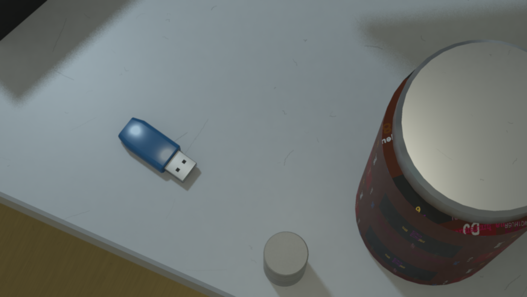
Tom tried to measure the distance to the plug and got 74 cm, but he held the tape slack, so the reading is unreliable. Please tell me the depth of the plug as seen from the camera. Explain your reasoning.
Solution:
True size ≈ 1.6 cm
Edges: (148, 163), (167, 137)
Size in pixels = √((167 − 148)² + (163 − 137)²) = 32 px
Focal length ≈ 1010 px
Distance from the camera = focal length × true size ÷ size in pixels = 1010 × 1.6 ÷ 32 = 50.5 cm
